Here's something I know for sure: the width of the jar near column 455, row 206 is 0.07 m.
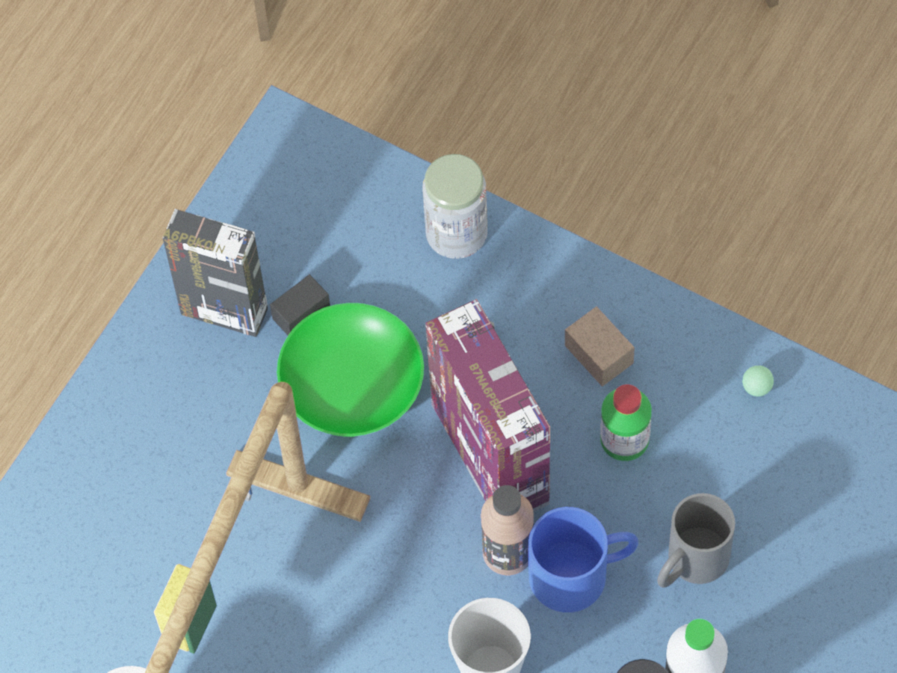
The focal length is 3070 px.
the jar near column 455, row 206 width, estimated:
0.07 m.
